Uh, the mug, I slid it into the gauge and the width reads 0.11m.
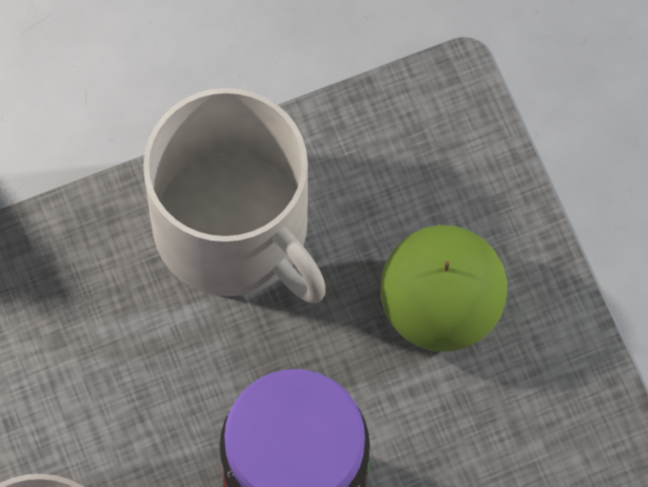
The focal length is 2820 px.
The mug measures 0.11m across.
